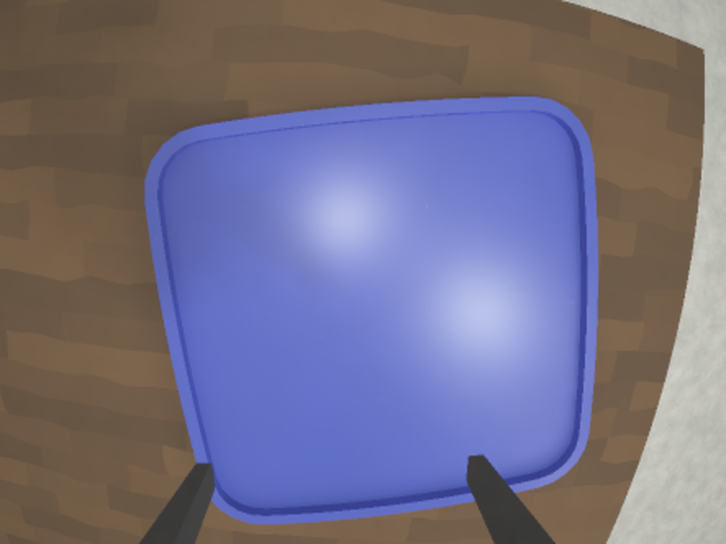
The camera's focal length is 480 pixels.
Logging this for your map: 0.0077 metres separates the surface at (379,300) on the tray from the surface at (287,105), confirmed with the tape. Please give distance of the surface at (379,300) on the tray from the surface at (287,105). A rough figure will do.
That 0.0077 metres doesn't fit this picture. I'd estimate 0.12 metres.
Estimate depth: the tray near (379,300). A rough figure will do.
0.26 metres
